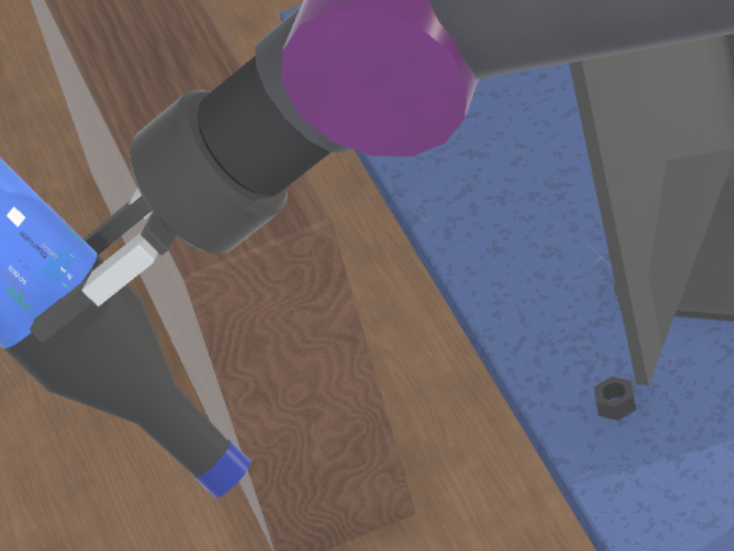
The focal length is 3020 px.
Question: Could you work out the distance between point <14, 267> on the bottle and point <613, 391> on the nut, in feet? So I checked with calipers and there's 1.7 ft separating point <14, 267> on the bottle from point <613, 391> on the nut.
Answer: 1.7 ft

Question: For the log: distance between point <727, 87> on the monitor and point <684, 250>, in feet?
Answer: About 0.4 ft

